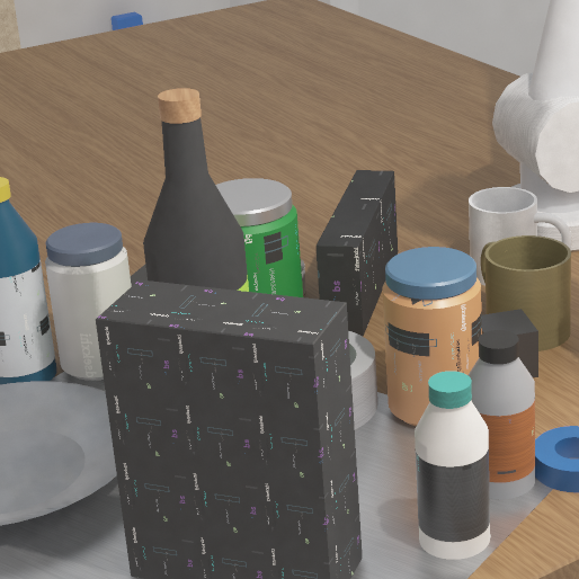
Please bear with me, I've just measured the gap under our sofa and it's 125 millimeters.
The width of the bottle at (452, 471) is 51 millimeters.
